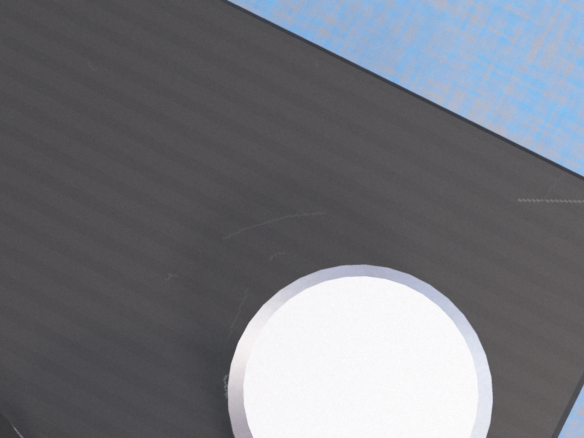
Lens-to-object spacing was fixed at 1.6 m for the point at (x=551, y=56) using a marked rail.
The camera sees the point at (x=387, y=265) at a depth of 0.718 m.
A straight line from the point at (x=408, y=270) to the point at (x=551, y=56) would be 0.912 m long.
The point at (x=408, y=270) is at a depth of 0.717 m.
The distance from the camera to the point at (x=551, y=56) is 1.6 m.
